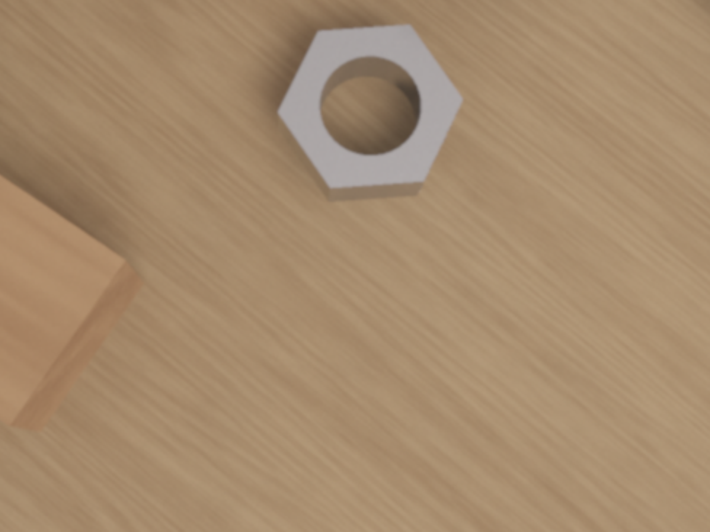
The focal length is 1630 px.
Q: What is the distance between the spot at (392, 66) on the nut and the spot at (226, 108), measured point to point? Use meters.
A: 0.044
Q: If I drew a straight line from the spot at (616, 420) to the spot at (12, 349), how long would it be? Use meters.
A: 0.147
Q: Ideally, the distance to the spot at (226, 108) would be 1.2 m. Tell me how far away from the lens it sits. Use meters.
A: 0.408
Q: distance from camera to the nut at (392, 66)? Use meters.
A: 0.395
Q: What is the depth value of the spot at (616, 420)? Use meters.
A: 0.402
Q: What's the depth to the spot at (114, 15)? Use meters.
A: 0.411
